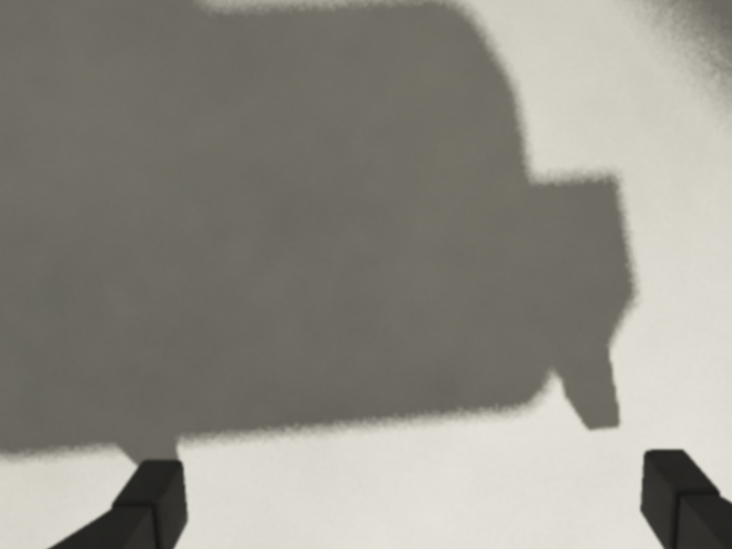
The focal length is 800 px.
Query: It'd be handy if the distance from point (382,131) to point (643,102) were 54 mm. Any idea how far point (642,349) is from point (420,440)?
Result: approximately 58 mm
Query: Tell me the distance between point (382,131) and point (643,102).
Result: approximately 68 mm
